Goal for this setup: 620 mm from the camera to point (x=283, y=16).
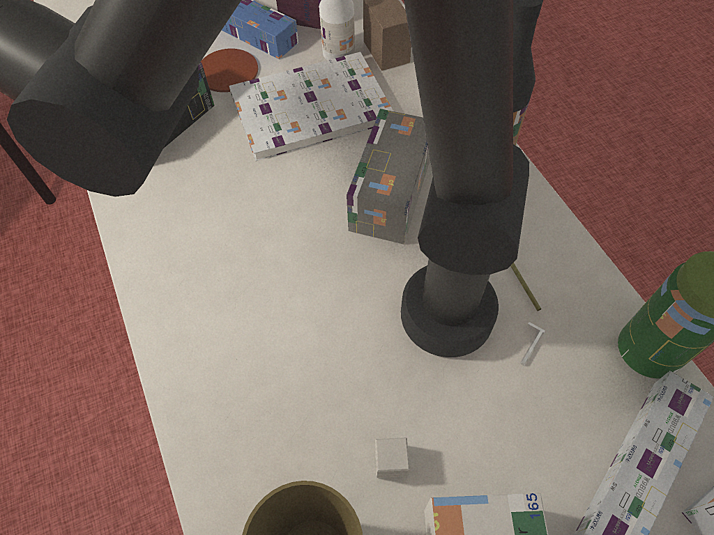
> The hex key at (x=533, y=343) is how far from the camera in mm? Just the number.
608
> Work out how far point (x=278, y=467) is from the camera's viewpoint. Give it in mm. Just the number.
553
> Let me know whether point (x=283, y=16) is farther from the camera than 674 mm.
yes
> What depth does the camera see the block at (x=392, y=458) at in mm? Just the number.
527
